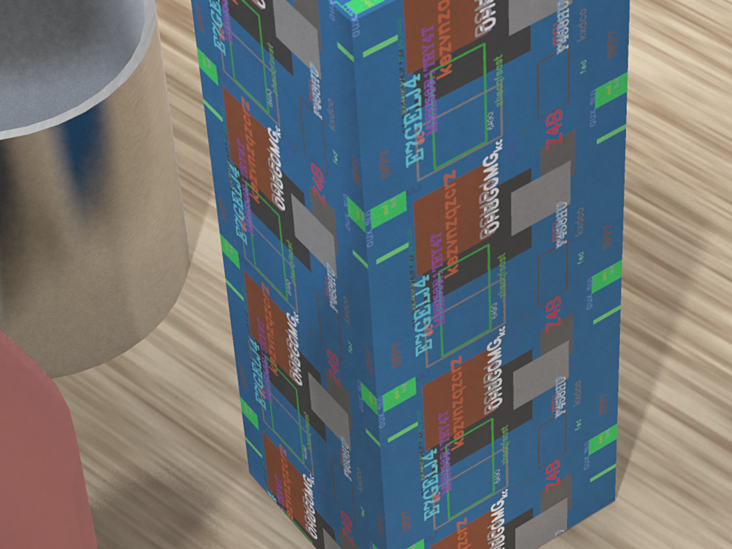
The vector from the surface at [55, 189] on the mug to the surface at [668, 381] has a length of 17.8 centimeters.
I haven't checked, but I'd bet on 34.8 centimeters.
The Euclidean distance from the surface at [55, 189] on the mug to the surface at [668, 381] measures 17.8 centimeters.
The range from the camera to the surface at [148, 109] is 74.2 centimeters.
